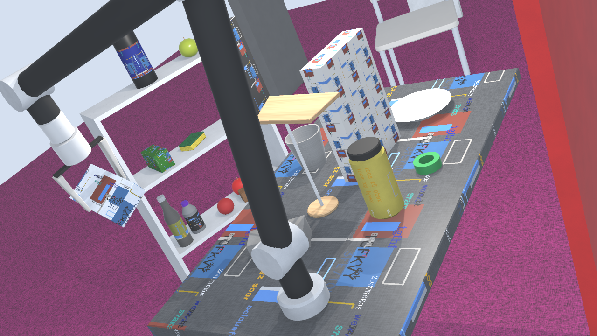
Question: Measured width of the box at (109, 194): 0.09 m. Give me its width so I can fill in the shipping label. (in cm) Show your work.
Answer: Actual size = 9.0 cm (your figure)
Answer: 9.0 cm
